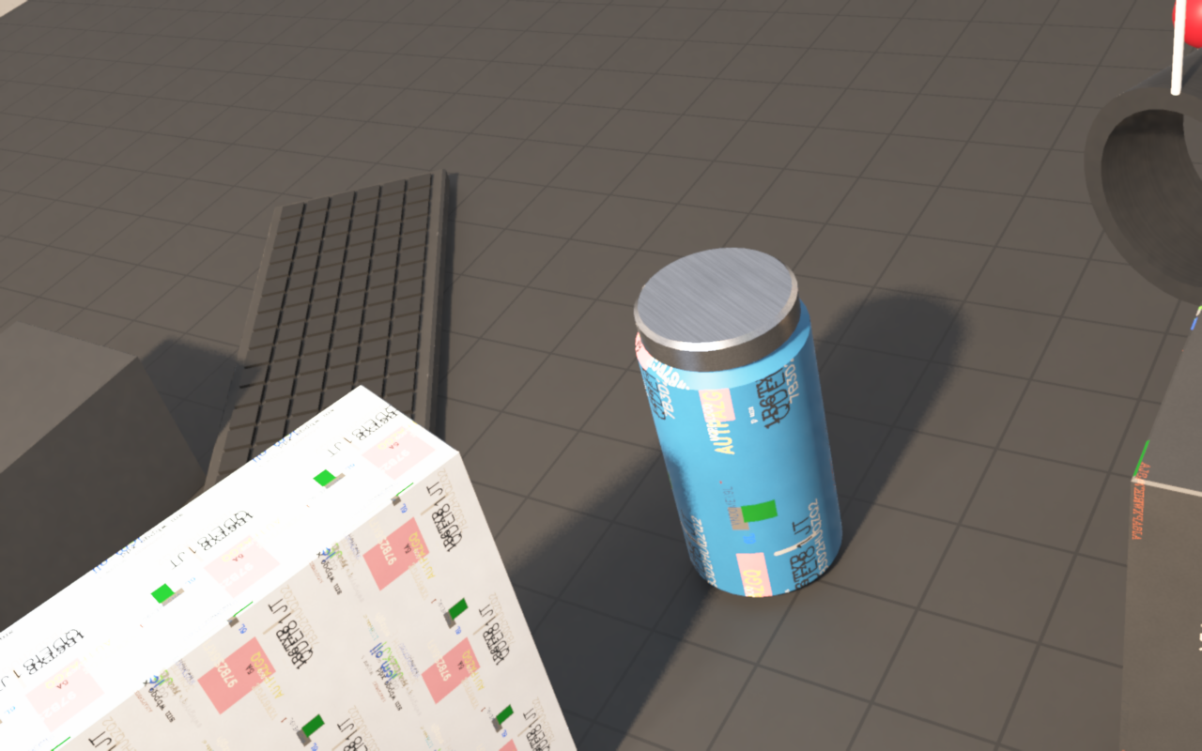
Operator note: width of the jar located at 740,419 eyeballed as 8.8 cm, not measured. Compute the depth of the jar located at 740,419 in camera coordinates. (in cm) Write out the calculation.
Physical size ≈ 7.0 cm
Opposite edges: (658, 435), (823, 409)
Size in the image = √((823 - 658)² + (435 - 409)²) = 167 px
Focal length ≈ 1330 px
Depth = focal length · physical size / size in the image = 1330 · 7.0 / 167 = 55.7 cm
